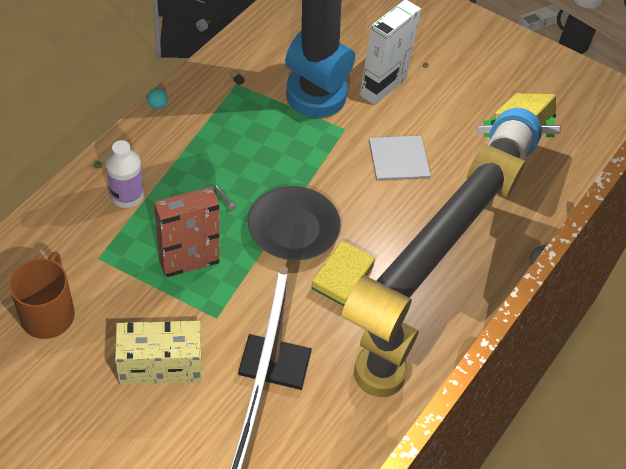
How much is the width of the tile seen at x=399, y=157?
That'd be about 0.1 m.

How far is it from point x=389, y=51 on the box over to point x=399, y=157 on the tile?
Around 0.19 m.

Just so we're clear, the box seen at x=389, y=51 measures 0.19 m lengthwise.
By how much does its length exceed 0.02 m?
That would be 0.17 m.

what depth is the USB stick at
Depth: 1.88 m.

